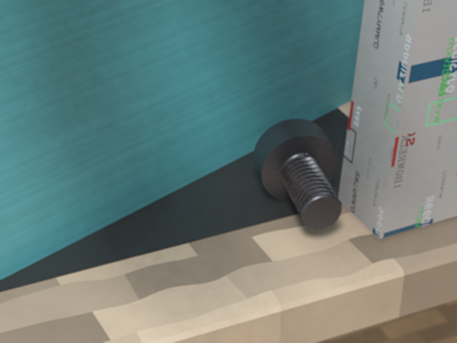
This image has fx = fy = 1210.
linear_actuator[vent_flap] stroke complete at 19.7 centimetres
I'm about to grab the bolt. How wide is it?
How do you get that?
Depth ≈ 58.5 cm
Edges: (268, 192), (336, 158)
Span in the image = √((336 − 268)² + (192 − 158)²) = 76 px
Physical span = depth × span in the image / focal length = 58.5 × 76 / 1210 = 3.7 cm
